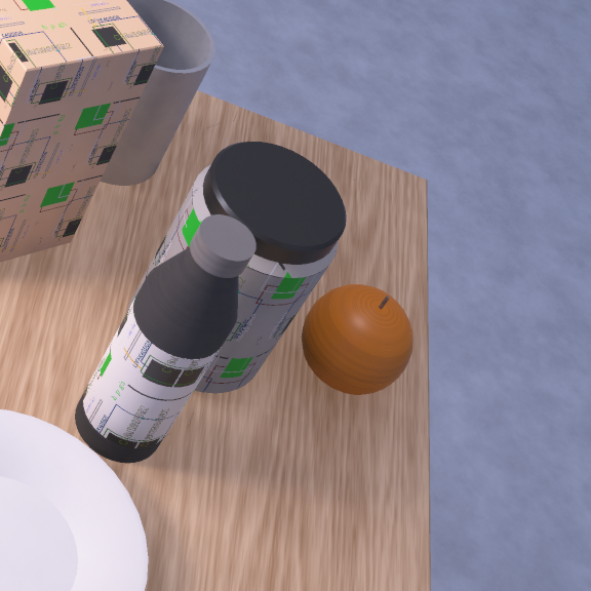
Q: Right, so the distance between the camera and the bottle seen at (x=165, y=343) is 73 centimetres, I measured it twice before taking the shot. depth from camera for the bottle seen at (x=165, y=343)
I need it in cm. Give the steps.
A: Depth = 73.0 cm (given)
Answer: 73.0 cm
